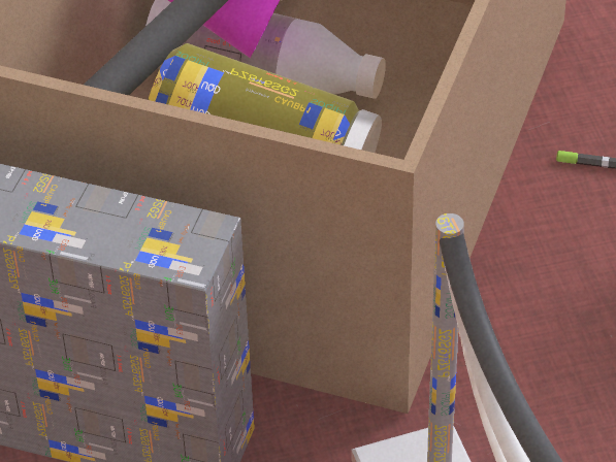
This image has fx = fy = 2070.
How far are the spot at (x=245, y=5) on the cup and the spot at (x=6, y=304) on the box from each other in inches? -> 12.5 inches
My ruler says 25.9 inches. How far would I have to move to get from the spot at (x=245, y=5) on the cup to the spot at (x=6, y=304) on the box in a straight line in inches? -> 25.9 inches
